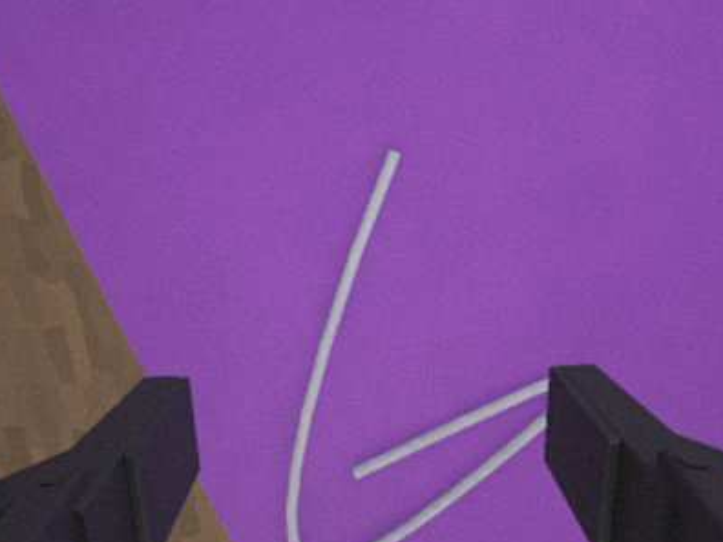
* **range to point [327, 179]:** 10 inches
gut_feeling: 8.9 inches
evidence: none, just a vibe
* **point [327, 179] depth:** 10 inches
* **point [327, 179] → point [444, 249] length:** 2.8 inches
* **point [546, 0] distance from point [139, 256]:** 9.4 inches
